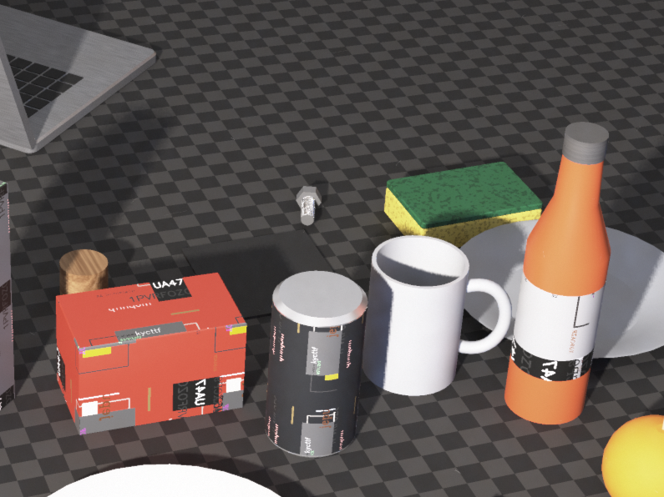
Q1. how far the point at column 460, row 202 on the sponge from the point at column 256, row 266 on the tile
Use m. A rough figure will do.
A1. 0.2

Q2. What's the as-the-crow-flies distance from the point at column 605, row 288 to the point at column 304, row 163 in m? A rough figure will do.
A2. 0.3

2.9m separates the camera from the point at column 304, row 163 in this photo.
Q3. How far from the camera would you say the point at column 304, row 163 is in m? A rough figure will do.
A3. 2.9

